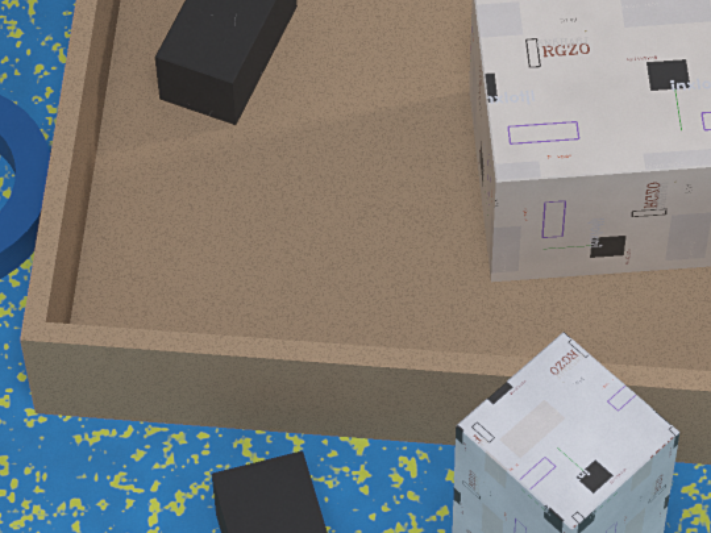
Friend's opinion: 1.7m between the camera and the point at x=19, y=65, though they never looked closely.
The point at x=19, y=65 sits 1.69m from the camera.
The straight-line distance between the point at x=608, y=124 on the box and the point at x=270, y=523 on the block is 0.25m.
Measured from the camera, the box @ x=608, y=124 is 1.55m away.
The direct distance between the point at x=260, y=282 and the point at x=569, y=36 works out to 0.2m.
